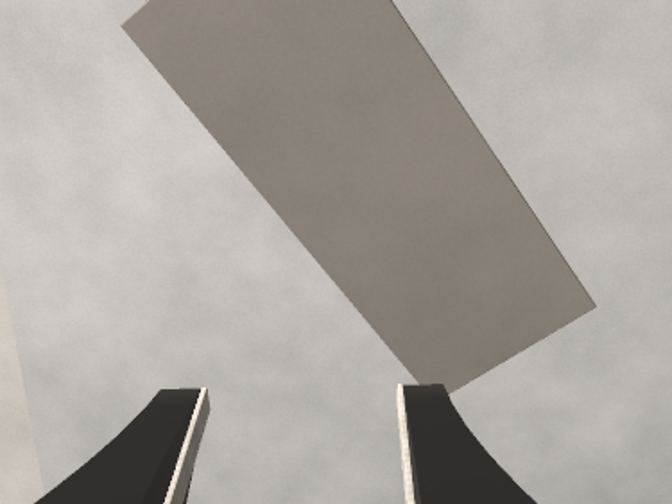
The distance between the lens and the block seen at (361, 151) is 18.1 centimetres.
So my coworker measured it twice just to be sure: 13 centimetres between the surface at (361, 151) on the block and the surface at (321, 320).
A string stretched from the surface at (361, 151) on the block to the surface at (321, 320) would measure 13 centimetres.
